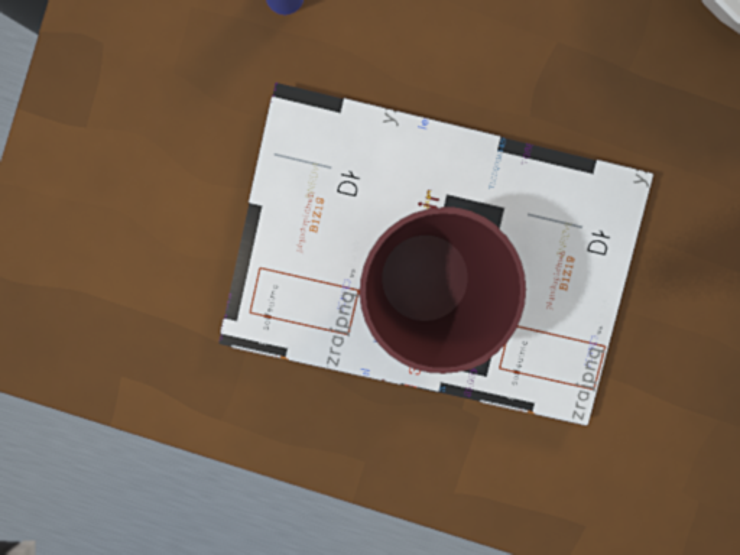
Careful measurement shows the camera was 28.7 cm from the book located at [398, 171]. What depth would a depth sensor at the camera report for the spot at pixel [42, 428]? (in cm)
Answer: 84.1 cm
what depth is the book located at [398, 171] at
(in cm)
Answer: 28.7 cm
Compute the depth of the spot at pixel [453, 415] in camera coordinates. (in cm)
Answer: 31.1 cm
